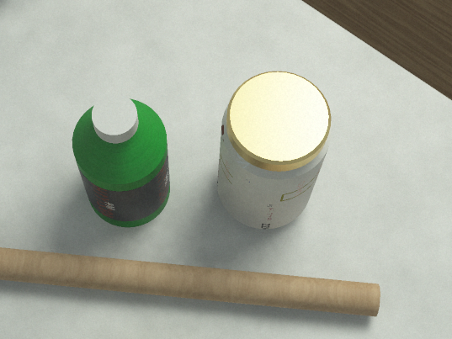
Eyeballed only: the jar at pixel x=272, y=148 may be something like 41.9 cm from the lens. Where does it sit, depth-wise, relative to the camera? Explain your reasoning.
Physical size: about 7.2 cm
Endpoints: (219, 145), (325, 154)
Size in pixels = sqrt((325 - 219)^2 + (154 - 145)^2) = 106 px
Focal length: about 840 px
Depth = focal length * physical size / size in pixels = 840 * 7.2 / 106 = 57.1 cm
